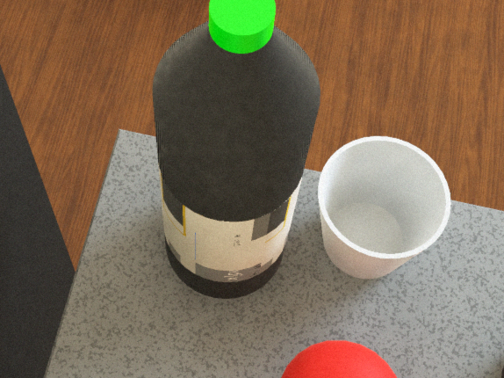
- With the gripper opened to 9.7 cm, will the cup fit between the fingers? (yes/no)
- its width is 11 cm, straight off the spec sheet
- No.
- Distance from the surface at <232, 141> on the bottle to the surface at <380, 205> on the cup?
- Approximately 33.8 cm.
